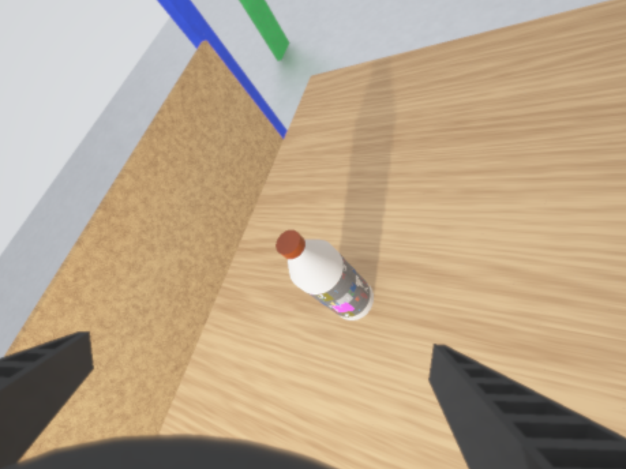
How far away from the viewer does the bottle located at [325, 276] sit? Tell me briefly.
0.375 meters, roughly.
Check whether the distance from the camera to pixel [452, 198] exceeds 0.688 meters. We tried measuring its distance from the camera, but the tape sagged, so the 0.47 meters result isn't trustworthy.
nope
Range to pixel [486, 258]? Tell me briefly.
Close to 0.439 meters.
